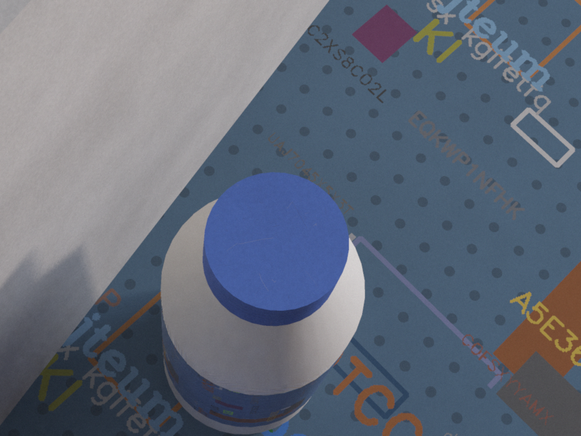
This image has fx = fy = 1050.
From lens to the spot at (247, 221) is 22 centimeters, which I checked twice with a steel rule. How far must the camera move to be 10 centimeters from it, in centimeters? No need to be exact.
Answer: 12 centimeters
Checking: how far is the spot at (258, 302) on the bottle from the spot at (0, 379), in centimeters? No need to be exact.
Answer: 10 centimeters
